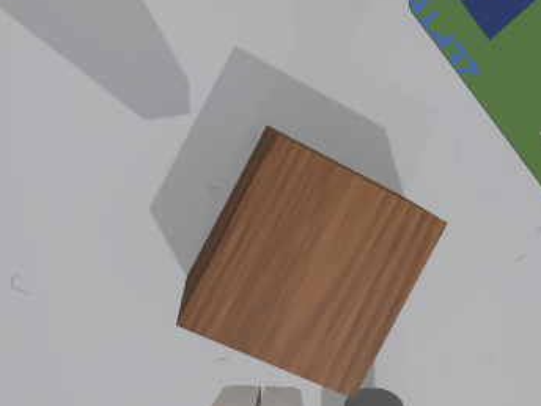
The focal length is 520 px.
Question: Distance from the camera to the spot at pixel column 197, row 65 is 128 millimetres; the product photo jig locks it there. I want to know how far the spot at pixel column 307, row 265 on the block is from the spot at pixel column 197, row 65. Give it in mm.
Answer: I get 56 millimetres.

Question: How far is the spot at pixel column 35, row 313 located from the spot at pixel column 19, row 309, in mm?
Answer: 4 millimetres

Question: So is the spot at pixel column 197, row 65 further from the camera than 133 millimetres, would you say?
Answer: No.

